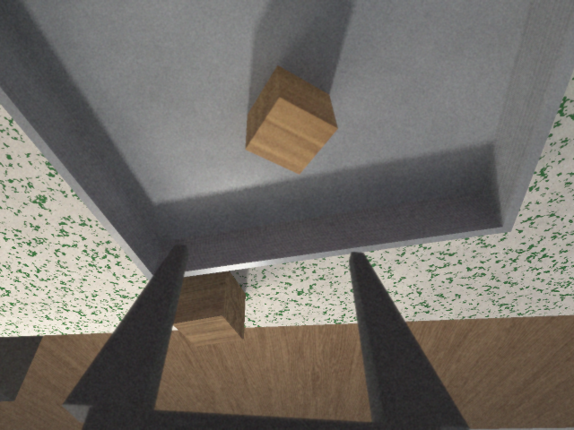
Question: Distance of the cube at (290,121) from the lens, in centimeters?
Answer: 15.8 centimetres

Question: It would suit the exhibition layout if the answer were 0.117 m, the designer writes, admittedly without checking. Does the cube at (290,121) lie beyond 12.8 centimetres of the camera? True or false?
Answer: true

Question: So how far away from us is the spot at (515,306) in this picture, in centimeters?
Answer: 35.3 centimetres

